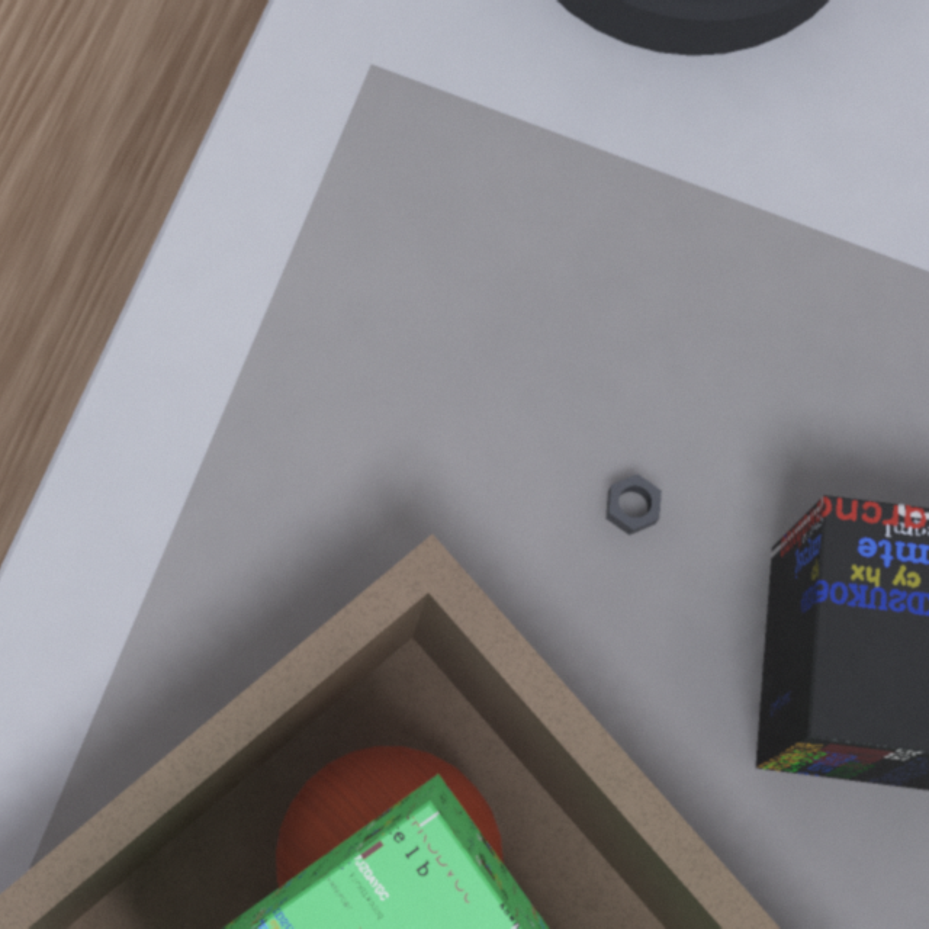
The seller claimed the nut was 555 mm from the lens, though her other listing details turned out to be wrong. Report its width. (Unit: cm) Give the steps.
Distance ~ 72.6 cm
Edges: (609, 487), (657, 521)
Apparent size = sqrt((657 - 609)**2 + (521 - 487)**2) = 59 px
Focal length ~ 2280 px
True size = distance * apparent size / focal length = 72.6 * 59 / 2280 = 1.9 cm
